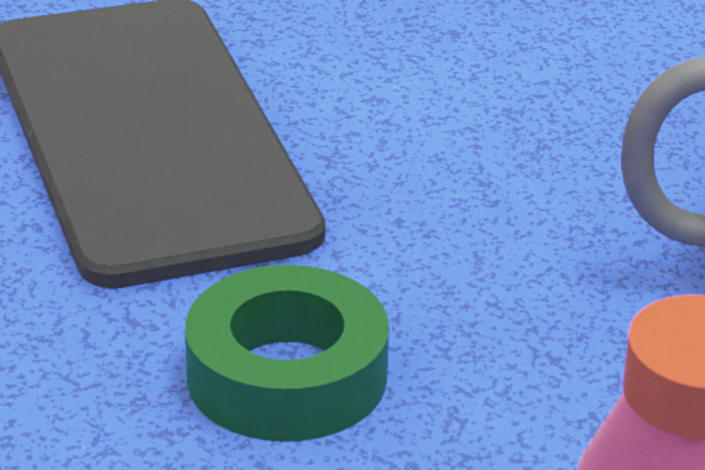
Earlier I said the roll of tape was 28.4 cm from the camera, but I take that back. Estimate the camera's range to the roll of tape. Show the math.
True size ≈ 5.5 cm
Edge pixels: (186, 353), (387, 353)
Apparent size = 387 - 186 = 201 px
Focal length ≈ 1990 px
Distance = focal length * true size / apparent size = 1990 * 5.5 / 201 = 54.5 cm
